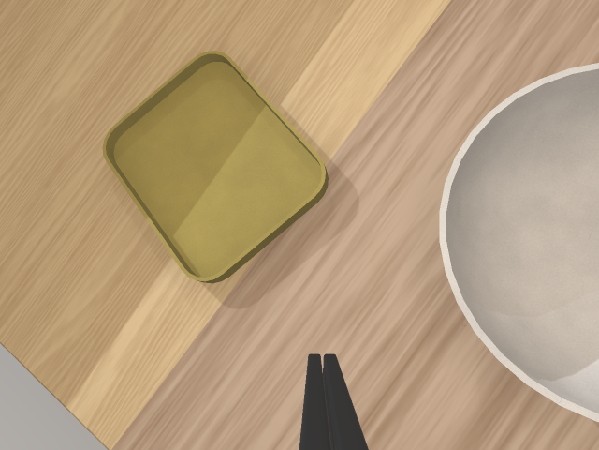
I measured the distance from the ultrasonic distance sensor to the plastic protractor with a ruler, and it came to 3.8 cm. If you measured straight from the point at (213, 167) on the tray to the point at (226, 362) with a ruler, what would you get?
~12.1 cm
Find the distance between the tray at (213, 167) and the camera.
~28.5 cm
